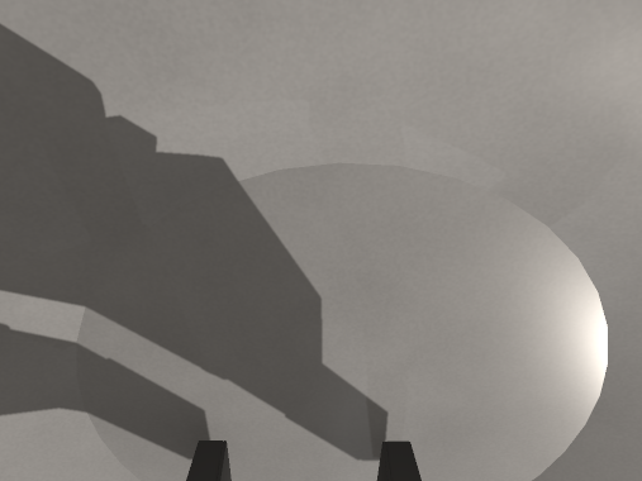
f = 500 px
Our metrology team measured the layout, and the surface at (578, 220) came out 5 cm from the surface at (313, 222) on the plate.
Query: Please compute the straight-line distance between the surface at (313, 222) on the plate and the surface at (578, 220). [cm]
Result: 5 cm
